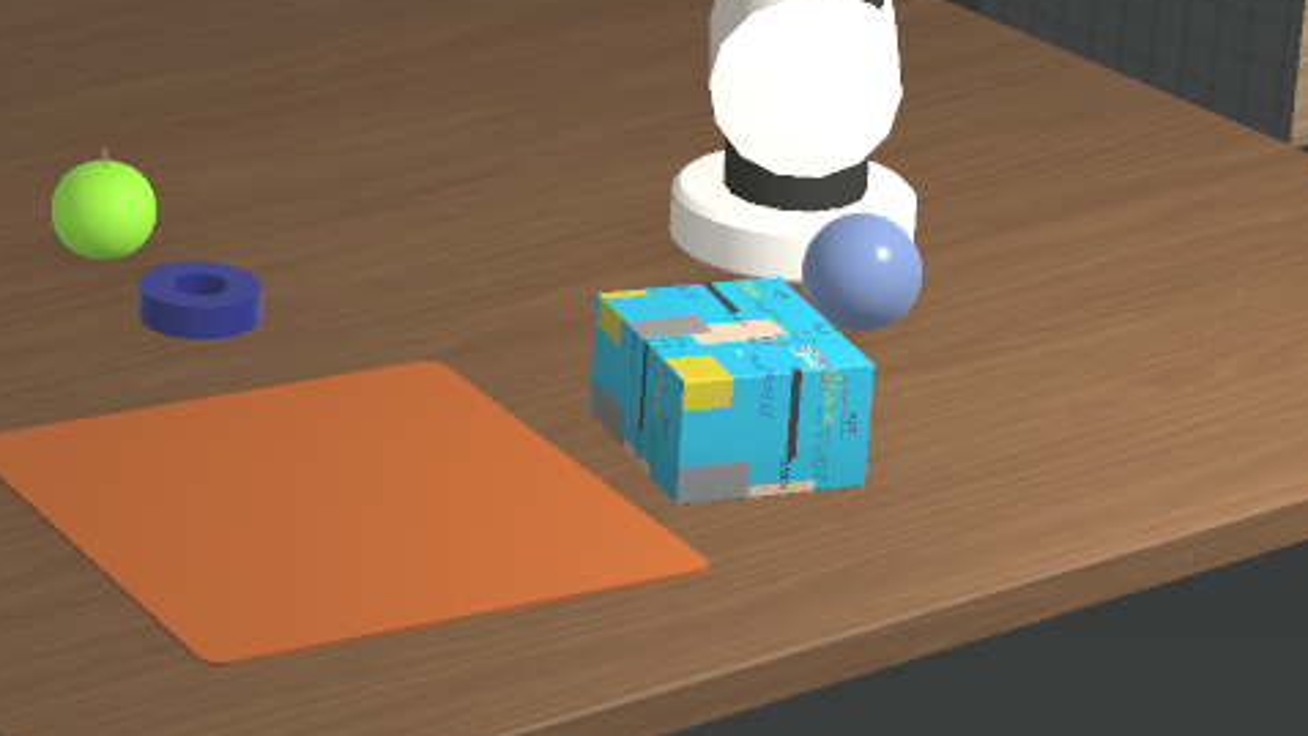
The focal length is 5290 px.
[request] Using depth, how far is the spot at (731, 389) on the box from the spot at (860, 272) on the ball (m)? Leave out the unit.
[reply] 0.23
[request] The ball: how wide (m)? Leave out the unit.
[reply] 0.06
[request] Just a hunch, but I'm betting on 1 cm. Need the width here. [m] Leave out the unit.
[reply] 0.06
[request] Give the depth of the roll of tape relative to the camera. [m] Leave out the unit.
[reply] 2.92
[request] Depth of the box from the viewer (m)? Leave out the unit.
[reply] 2.71
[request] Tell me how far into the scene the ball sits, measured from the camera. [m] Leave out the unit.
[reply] 2.92
